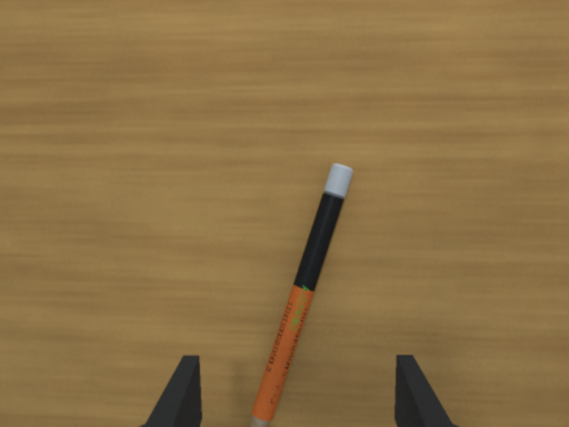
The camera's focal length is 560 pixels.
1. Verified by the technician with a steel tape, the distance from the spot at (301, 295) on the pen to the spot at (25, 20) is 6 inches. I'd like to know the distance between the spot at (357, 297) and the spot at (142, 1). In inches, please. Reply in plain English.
It comes to 5 inches.
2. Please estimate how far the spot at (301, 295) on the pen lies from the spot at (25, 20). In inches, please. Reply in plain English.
From what you told me, 6 inches.
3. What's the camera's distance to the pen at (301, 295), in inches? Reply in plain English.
Depth: 8 inches.
